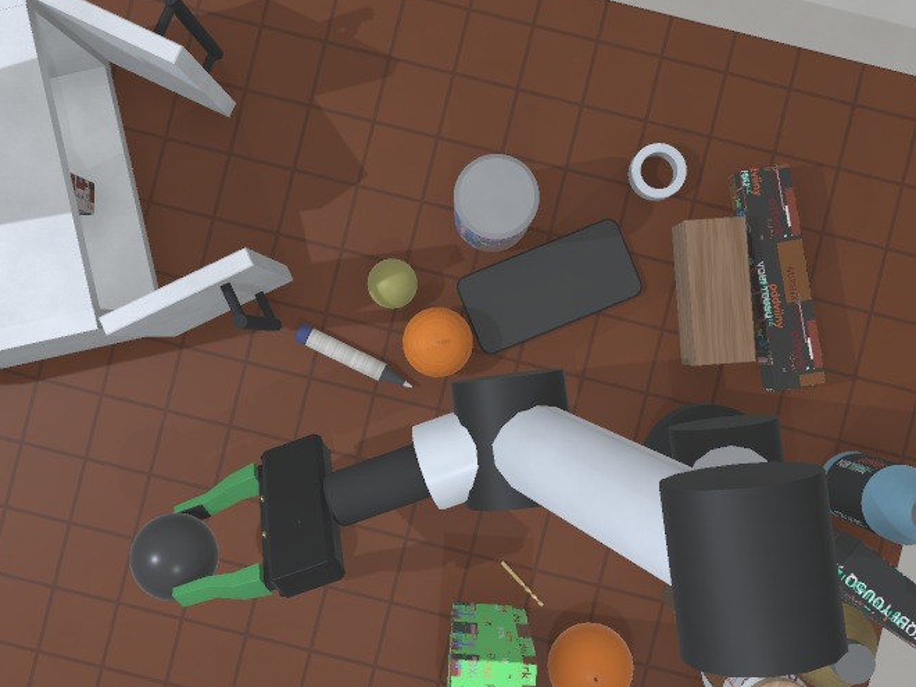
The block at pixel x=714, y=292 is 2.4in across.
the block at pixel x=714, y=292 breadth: 2.4in
